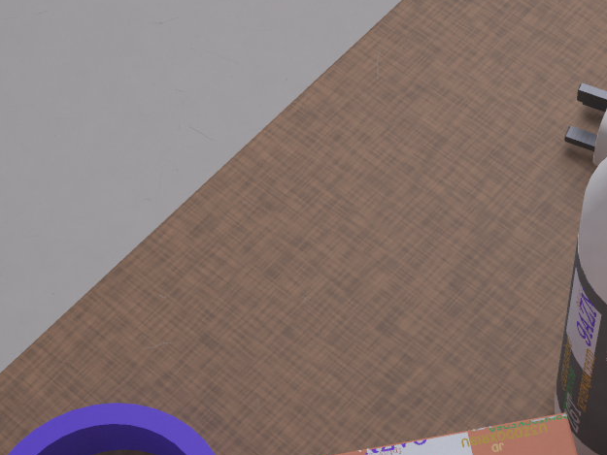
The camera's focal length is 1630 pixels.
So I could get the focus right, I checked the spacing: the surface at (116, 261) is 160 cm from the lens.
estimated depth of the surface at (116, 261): 160 cm
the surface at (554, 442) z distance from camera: 41 cm
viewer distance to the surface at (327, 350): 59 cm
